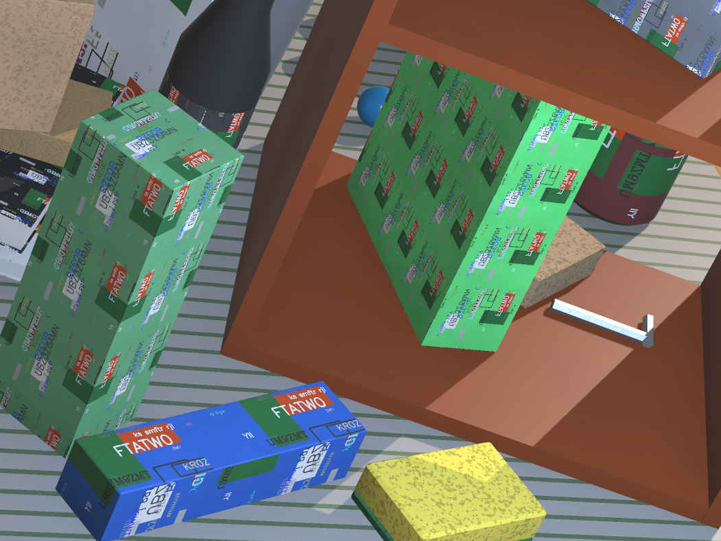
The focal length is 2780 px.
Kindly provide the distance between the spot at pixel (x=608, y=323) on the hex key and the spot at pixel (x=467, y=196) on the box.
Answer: 0.6ft
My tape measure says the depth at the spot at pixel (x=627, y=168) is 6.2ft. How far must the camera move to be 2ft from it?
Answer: 4.2ft
